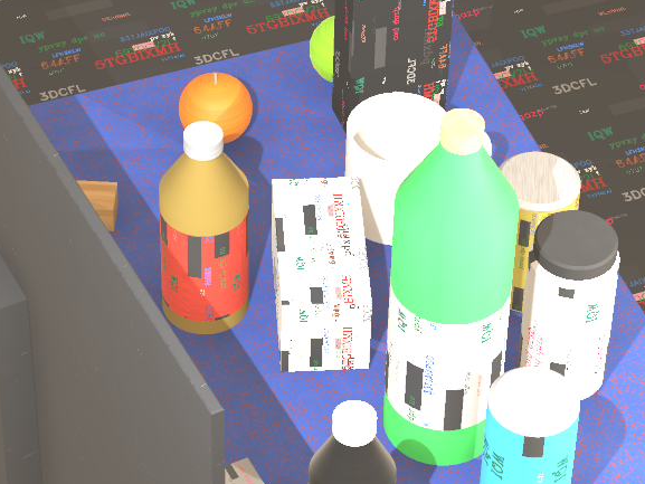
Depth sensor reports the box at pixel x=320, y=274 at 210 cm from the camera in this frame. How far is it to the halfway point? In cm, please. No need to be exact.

It works out to 105 cm.

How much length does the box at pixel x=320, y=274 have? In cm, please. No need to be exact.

The true length of the box at pixel x=320, y=274, not its pixel size, is 16 cm.

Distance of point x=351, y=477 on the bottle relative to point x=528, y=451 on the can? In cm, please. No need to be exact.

Straight-line distance, point x=528, y=451 on the can to point x=351, y=477 on the bottle: 15 cm.

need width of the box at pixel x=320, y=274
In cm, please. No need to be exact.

The true width of the box at pixel x=320, y=274 is 7 cm.

